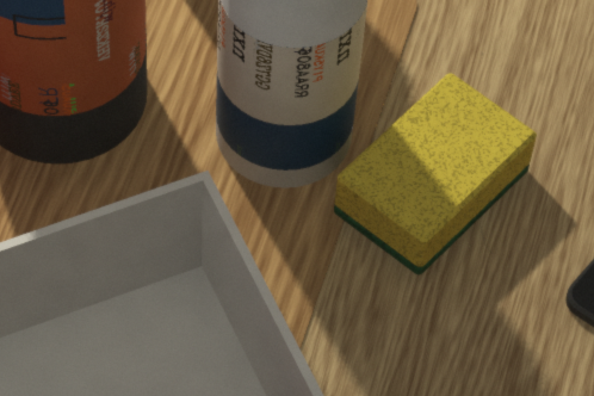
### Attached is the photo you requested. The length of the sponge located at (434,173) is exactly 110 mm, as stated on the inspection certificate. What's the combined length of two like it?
That would be 220 mm.

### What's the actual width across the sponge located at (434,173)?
75 mm wide.

